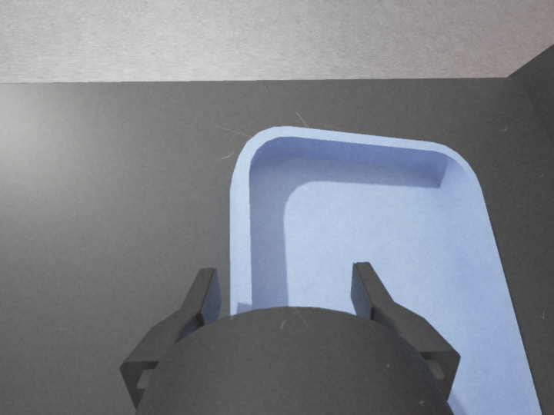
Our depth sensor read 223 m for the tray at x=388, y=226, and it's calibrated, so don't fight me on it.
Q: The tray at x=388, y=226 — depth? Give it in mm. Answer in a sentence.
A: About 223 millimetres, going by the photo. Is 223 m a typo?
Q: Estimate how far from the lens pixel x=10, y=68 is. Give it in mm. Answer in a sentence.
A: I'd estimate 971 millimetres.
